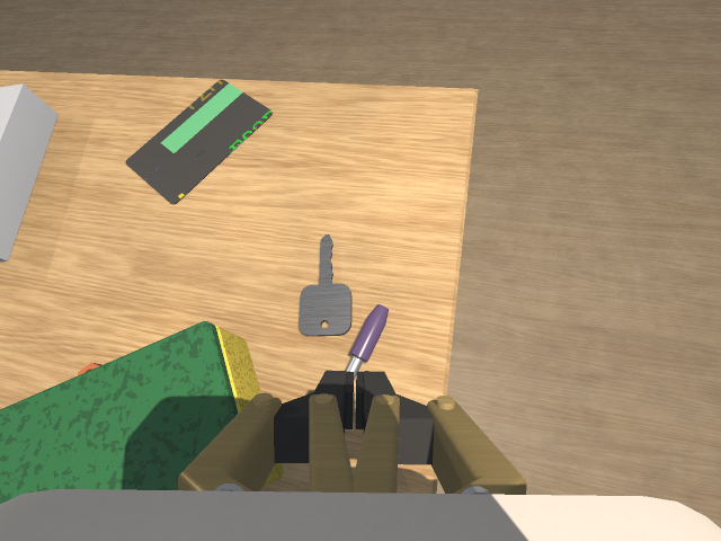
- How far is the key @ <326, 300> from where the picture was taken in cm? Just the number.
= 18.5
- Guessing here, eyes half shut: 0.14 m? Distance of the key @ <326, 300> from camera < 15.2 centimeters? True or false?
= False
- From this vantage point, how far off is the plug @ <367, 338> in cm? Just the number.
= 16.9
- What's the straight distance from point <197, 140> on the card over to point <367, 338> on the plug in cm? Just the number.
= 17.1
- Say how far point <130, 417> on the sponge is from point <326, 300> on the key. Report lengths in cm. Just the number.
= 9.2
